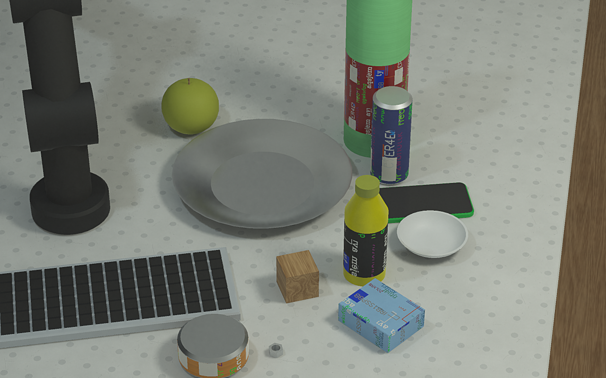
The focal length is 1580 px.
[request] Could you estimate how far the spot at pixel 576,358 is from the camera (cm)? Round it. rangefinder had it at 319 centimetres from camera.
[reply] It's 319 centimetres away.
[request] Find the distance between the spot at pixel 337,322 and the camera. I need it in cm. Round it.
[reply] The camera is 196 centimetres from the spot at pixel 337,322.
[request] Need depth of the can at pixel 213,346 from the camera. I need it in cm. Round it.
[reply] That's 187 centimetres.
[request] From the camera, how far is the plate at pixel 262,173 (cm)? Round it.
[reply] The camera is 219 centimetres from the plate at pixel 262,173.
